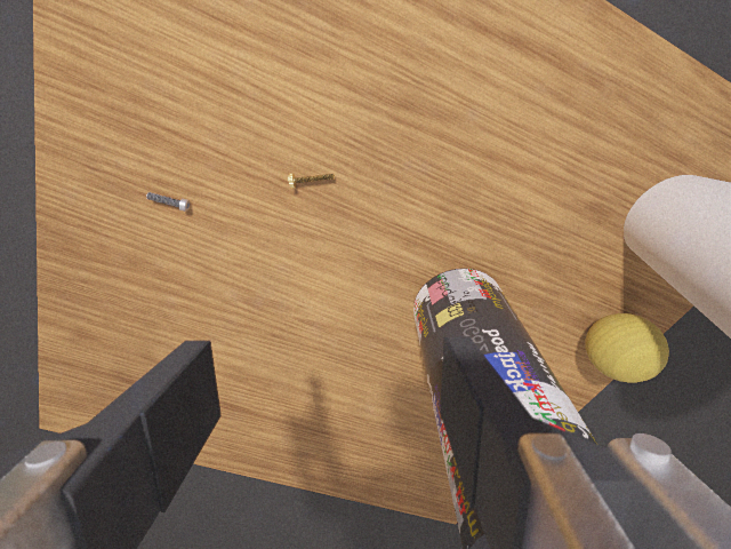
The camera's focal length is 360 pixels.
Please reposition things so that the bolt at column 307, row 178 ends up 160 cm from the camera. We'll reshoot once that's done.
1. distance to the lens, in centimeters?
Maybe 17 cm.
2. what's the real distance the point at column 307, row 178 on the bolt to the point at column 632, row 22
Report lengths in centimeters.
Looks like 15 cm.
